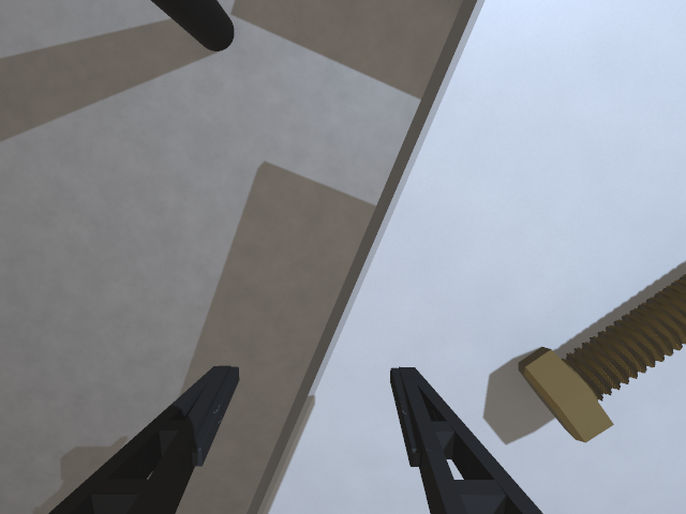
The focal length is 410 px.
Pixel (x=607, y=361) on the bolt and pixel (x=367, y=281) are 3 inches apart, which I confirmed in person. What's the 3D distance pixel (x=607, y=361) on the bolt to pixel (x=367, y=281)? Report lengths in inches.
3
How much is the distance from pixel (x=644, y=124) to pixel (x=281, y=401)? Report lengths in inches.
40
